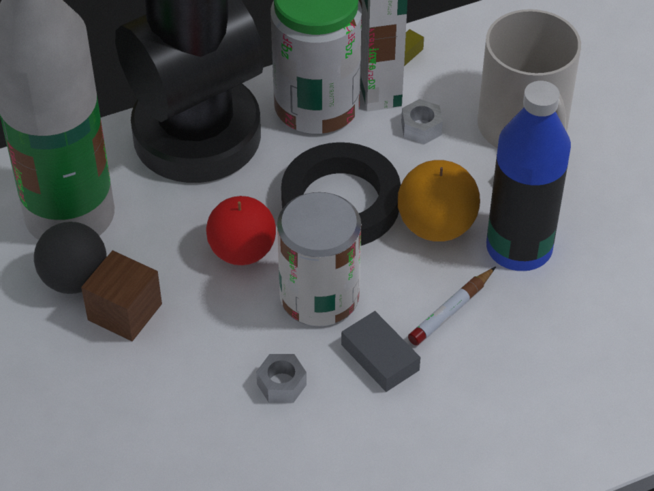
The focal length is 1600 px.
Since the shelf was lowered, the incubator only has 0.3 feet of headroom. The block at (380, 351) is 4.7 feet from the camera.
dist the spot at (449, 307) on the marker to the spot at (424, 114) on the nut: 0.8 feet.
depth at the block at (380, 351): 4.7 feet.
